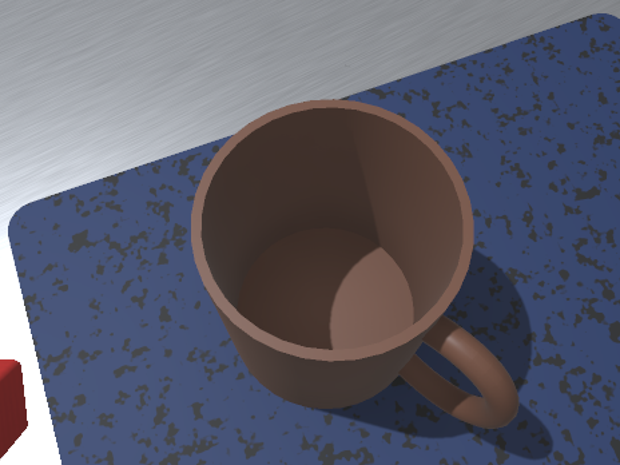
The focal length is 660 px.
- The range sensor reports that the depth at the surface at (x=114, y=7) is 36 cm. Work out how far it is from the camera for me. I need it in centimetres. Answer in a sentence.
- Relative to the camera, the surface at (x=114, y=7) sits at a depth of 36 cm.
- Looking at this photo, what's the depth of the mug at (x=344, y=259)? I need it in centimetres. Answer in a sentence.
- The depth at the mug at (x=344, y=259) is 30 cm.
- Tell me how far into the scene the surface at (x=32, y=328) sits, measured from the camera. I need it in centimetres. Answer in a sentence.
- Seen from the camera, the surface at (x=32, y=328) lies at a depth of 29.3 cm.
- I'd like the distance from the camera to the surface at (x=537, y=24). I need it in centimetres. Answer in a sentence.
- Along the camera's viewing axis, the surface at (x=537, y=24) is 35.5 cm out.
